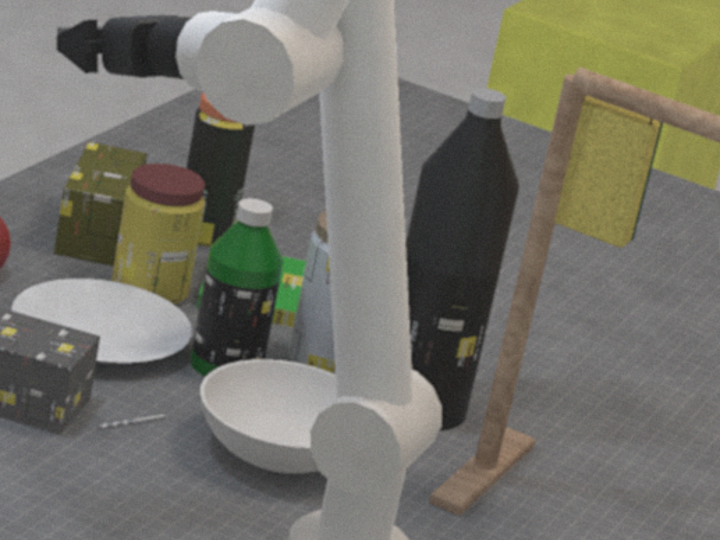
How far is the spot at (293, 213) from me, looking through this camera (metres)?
2.57 metres
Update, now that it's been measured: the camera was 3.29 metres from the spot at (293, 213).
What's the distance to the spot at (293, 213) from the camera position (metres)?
3.29 metres
